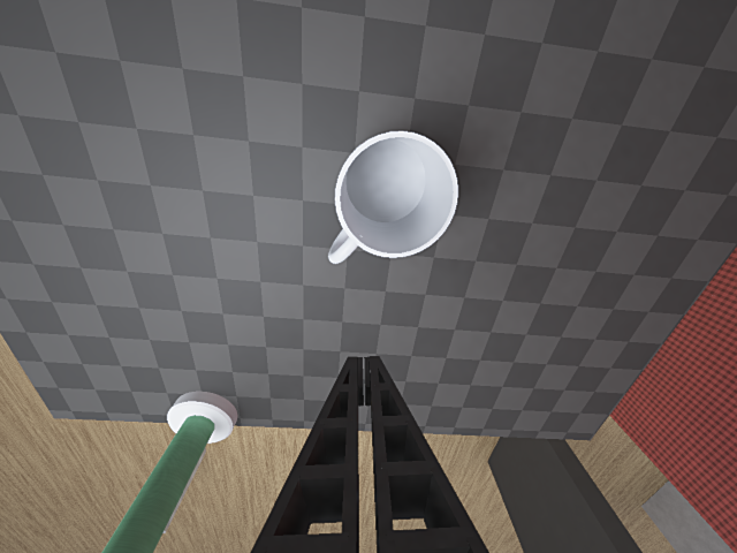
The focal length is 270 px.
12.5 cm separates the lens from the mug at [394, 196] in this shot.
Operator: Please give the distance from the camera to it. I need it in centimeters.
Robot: 12.5 cm, as you mentioned.
